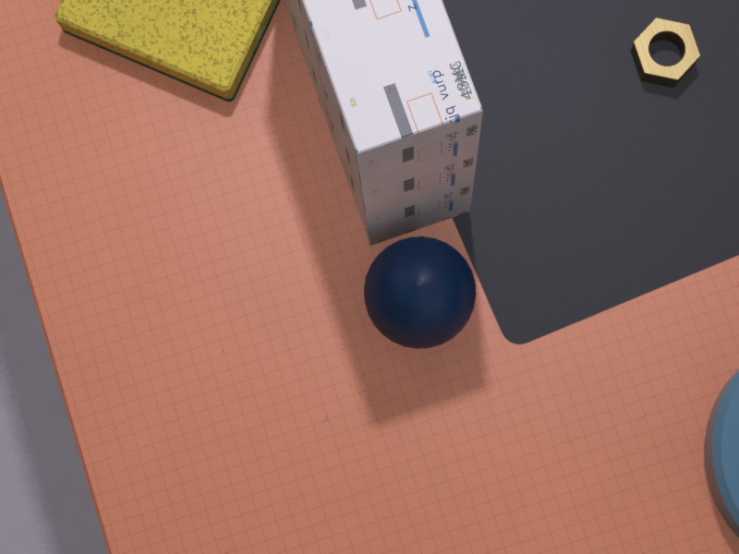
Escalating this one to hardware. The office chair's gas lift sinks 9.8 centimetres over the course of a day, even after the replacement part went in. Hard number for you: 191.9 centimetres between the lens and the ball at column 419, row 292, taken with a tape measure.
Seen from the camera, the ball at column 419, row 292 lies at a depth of 191.9 centimetres.
